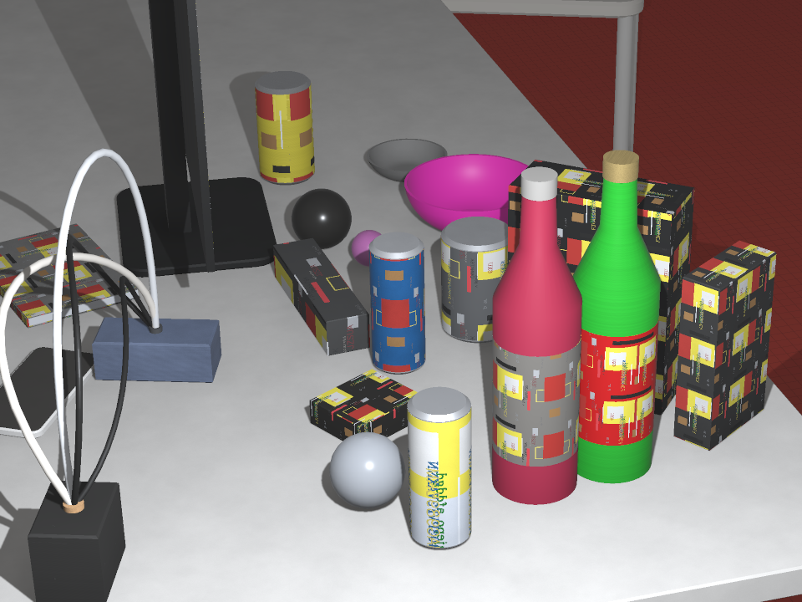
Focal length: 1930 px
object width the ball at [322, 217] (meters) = 0.06
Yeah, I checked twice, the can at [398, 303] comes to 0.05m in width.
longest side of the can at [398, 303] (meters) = 0.13
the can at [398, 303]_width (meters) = 0.05
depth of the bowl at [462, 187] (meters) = 2.13
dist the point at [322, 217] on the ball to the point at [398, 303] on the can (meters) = 0.26
